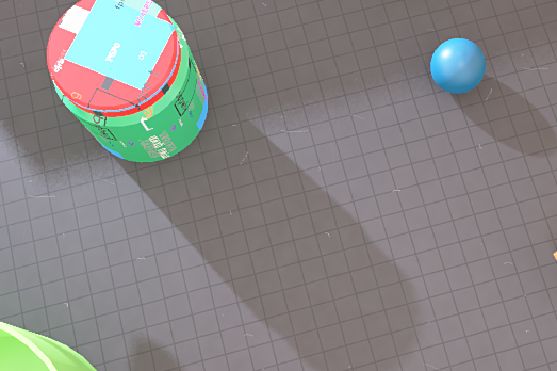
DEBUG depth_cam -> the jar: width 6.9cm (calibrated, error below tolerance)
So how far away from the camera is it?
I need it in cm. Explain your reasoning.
Physical size = 6.9 cm (given)
Edges: (80, 121), (180, 30)
Size in the image = sqrt((180 - 80)^2 + (121 - 30)^2) = 135 px
Focal length ≈ 780 px
Depth = focal length * physical size / size in the image = 780 * 6.9 / 135 = 39.9 cm
